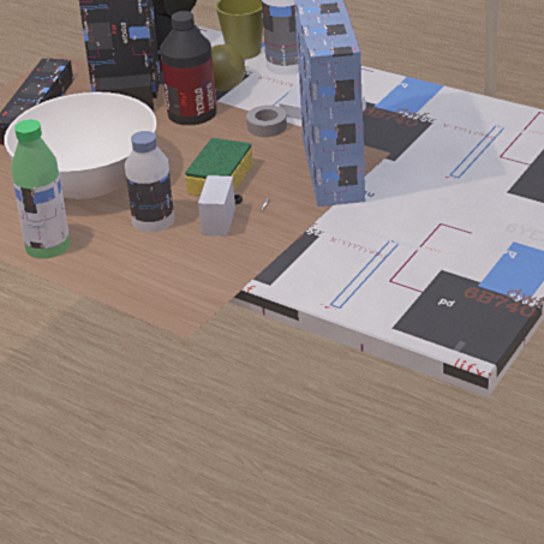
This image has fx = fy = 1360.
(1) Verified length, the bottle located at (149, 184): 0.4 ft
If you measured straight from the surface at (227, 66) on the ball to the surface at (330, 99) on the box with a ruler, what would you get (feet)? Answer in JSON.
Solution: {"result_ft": 1}
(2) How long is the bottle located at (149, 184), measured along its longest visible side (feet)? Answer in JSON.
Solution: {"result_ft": 0.4}
